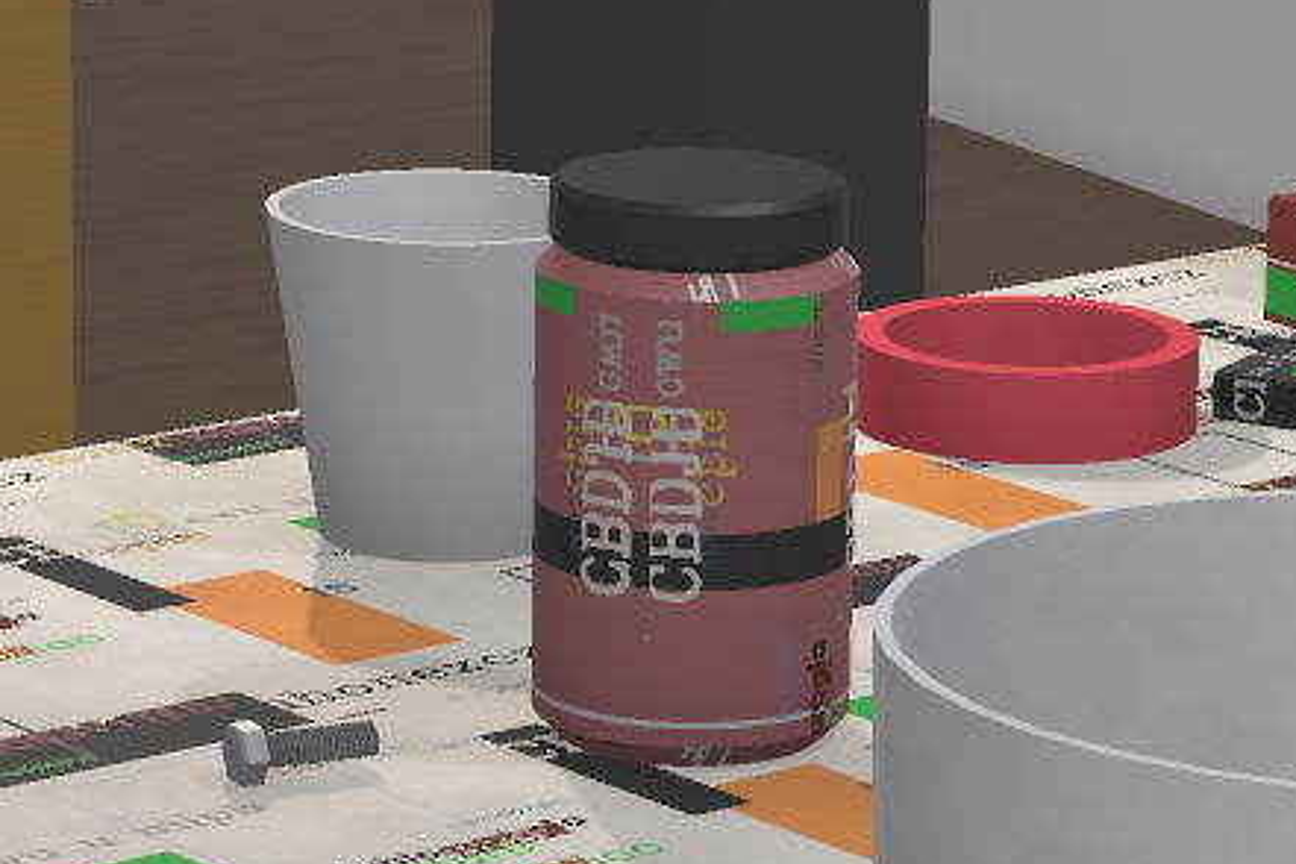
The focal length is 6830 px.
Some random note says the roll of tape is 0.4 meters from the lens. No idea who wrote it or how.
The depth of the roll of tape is 1.8 meters.
